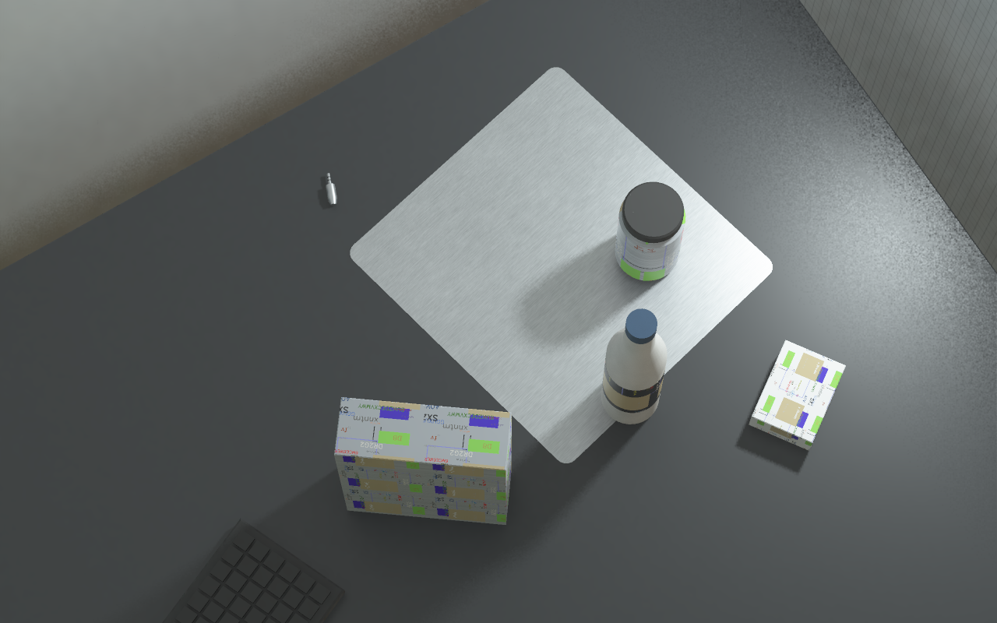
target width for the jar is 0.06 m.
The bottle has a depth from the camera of 2.39 m.
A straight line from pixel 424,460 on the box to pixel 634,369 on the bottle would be 0.23 m long.
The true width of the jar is 0.07 m.
